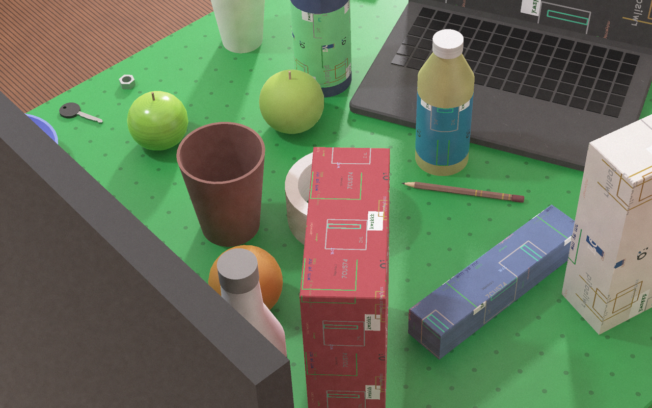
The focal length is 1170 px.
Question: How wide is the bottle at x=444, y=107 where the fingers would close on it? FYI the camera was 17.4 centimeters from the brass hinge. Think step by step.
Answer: Distance ≈ 118.1 cm
Edges: (417, 101), (472, 103)
Size in the image = √((472 - 417)² + (103 - 101)²) = 55 px
Physical size = distance · size in the image / focal length = 118.1 · 55 / 1170 = 5.6 cm
